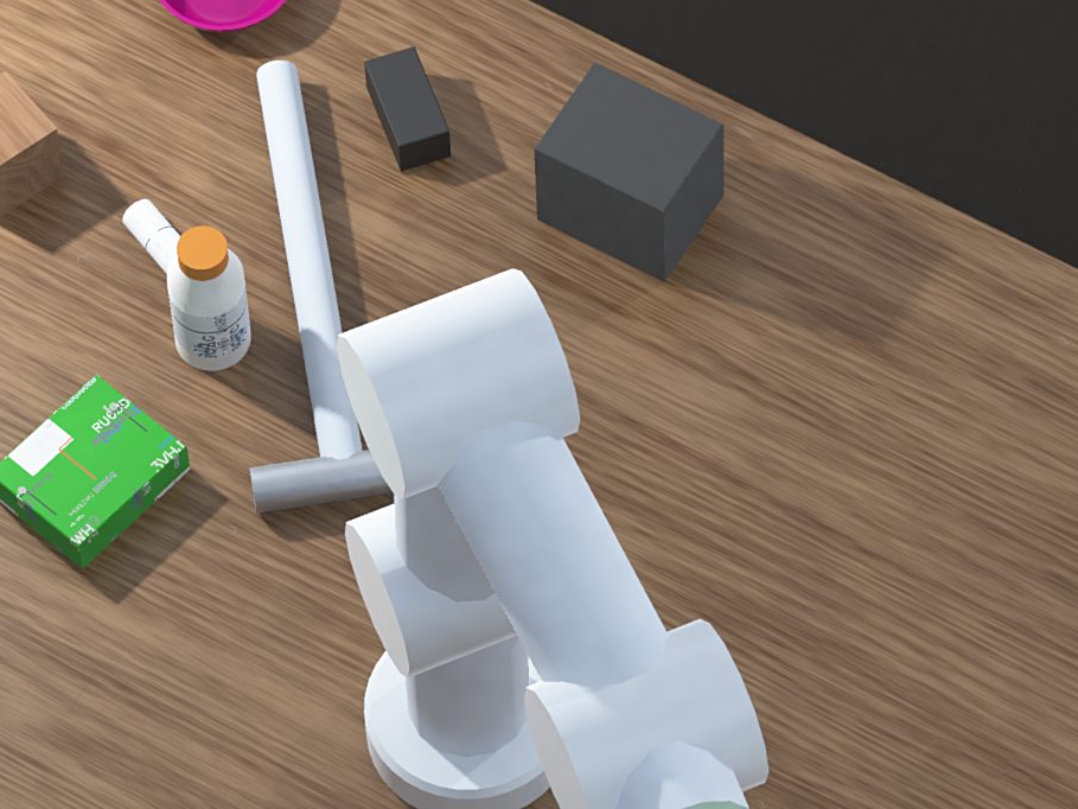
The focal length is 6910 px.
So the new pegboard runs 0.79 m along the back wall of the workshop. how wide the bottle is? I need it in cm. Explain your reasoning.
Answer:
Distance from the camera ~ 407.6 cm
Opposite edges: (170, 303), (246, 293)
Apparent size = sqrt((246 - 170)**2 + (303 - 293)**2) = 77 px
True size = distance from the camera * apparent size / focal length = 407.6 * 77 / 6910 = 4.5 cm
